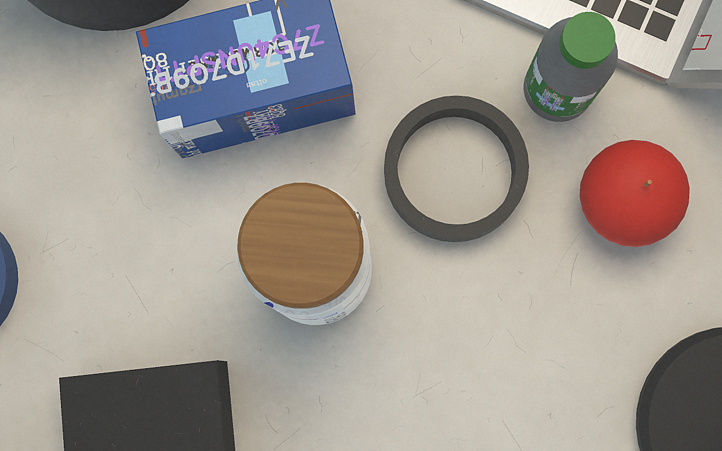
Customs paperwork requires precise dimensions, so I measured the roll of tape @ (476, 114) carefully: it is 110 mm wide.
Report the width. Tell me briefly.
110 mm
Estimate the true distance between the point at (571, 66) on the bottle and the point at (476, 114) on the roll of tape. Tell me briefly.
106 mm
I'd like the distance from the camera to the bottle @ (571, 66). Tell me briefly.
Depth: 748 mm.
